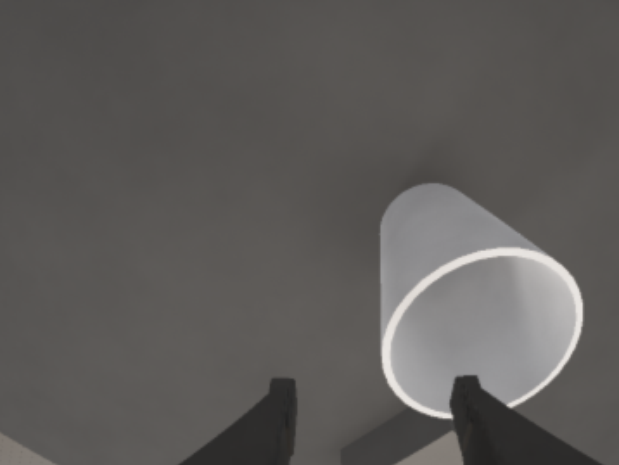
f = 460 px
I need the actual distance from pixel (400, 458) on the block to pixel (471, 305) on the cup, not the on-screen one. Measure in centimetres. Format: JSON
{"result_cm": 13}
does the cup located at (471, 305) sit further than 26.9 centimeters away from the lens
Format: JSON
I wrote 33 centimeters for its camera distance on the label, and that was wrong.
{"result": false}
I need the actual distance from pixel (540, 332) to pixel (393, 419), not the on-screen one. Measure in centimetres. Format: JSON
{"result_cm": 17.1}
